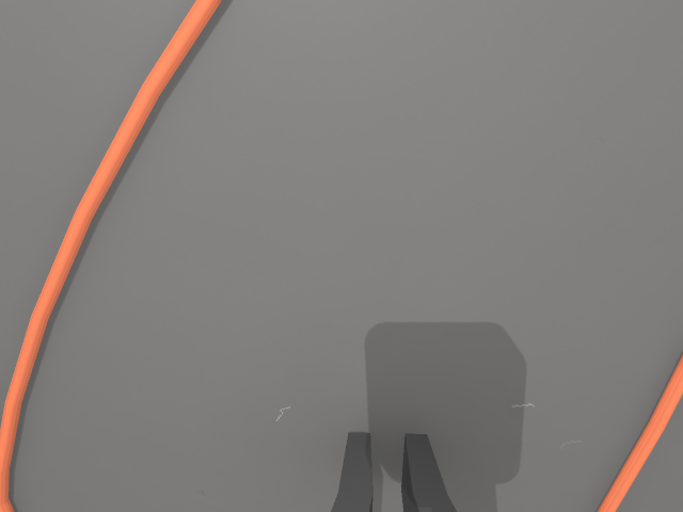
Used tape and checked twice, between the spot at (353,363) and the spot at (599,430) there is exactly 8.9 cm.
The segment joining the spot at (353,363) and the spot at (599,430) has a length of 8.9 cm.
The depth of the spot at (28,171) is 15.1 cm.
